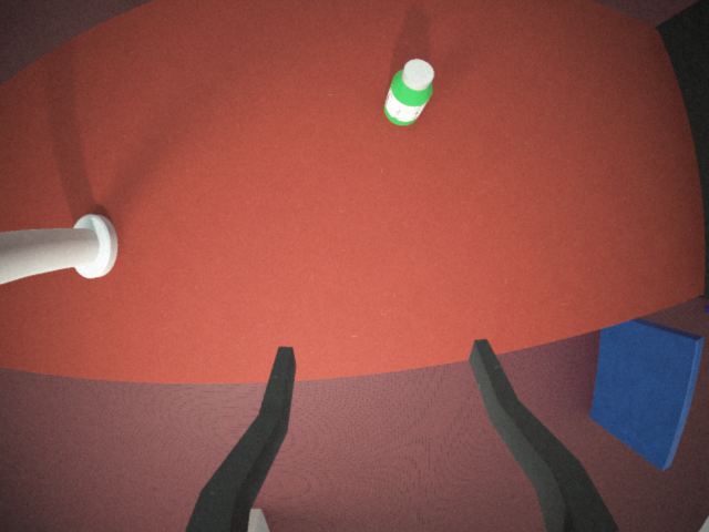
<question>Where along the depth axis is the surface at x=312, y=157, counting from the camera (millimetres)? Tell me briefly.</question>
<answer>379 mm or so.</answer>
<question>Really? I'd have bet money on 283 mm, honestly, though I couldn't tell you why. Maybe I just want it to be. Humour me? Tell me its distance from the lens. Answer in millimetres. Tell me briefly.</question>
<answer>379 mm or so.</answer>
